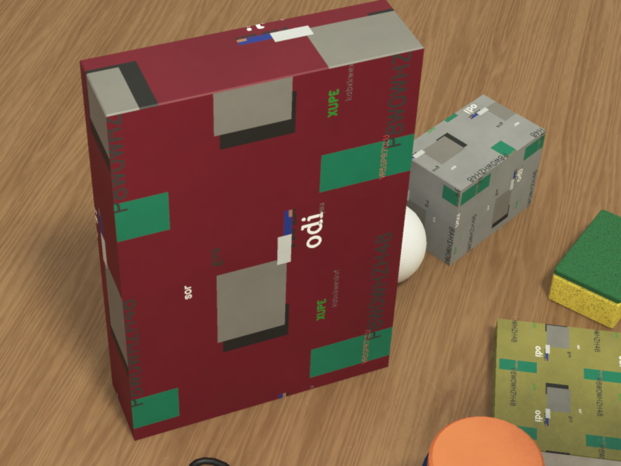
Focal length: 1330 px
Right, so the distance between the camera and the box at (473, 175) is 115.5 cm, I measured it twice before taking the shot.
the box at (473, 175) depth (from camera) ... 115.5 cm
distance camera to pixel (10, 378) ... 108.9 cm
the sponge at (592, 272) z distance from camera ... 114.9 cm
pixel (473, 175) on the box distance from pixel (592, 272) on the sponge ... 13.3 cm
